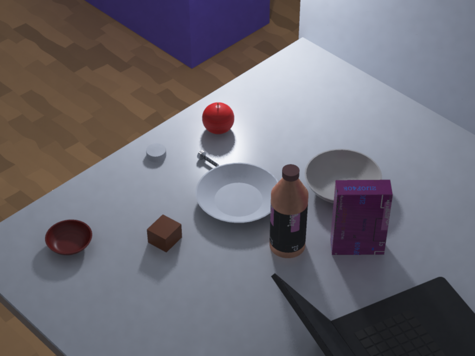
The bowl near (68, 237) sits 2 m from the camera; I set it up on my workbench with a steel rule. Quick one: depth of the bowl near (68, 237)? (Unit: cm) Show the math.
Depth = 200.0 cm (from the question)
There's nothing to calculate: the depth is 200.0 cm.
